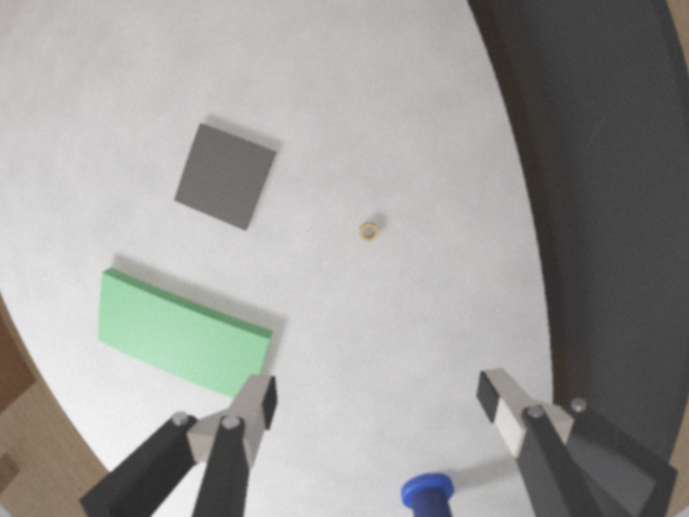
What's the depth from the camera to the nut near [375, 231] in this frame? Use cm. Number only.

39.8

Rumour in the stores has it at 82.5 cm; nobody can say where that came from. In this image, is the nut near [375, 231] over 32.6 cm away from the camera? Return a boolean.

true

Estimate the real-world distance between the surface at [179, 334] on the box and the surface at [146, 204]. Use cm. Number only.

16.4

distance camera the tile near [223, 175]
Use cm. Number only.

38.1

